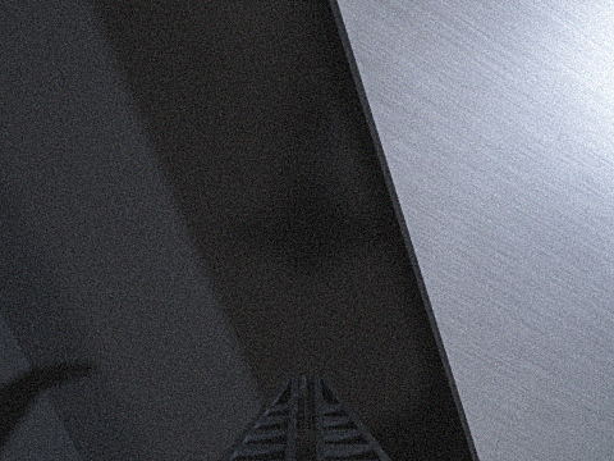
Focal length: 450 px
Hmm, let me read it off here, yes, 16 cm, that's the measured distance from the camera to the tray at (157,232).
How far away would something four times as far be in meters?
0.64 m

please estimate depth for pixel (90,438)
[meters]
about 0.18 m

